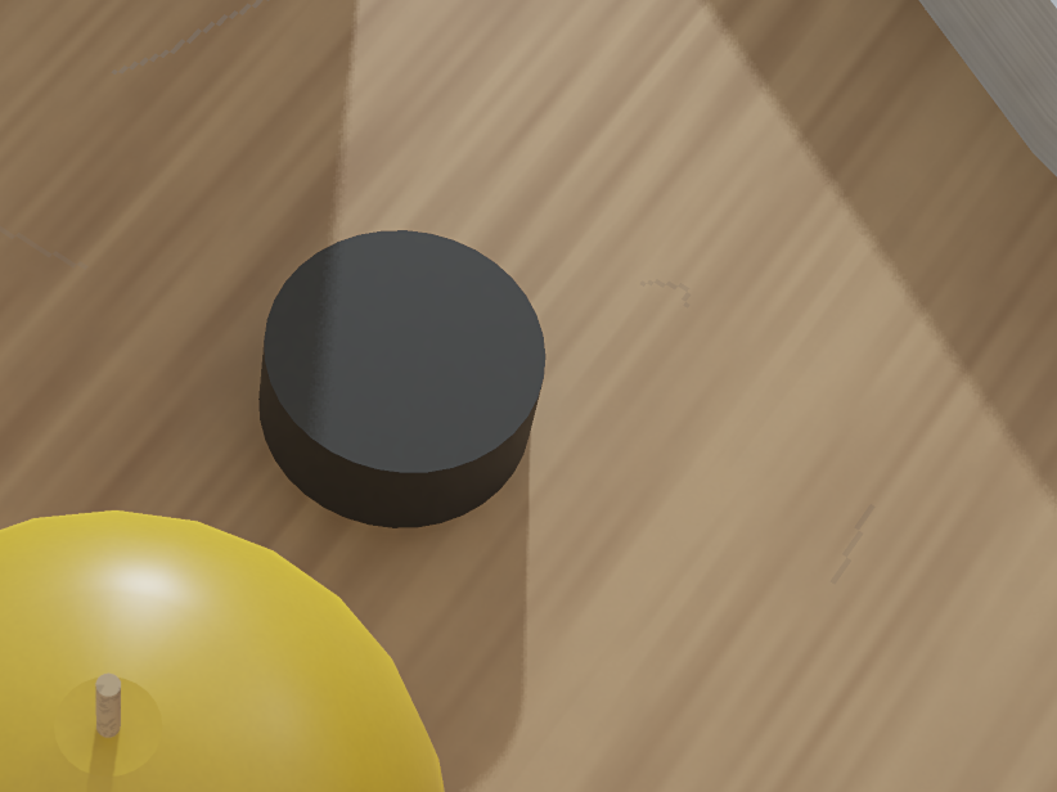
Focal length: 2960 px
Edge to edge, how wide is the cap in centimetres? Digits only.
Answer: 3.7
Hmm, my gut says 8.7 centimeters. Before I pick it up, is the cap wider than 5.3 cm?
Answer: no
